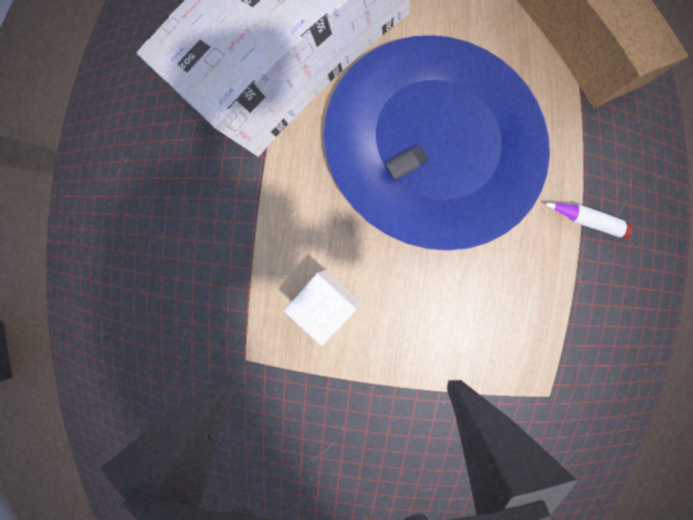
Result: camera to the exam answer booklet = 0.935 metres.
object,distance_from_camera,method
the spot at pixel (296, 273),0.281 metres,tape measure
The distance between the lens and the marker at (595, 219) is 0.231 metres.
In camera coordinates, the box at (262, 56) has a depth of 0.193 metres.
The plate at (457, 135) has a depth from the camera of 0.255 metres.
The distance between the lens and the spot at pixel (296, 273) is 0.281 metres.
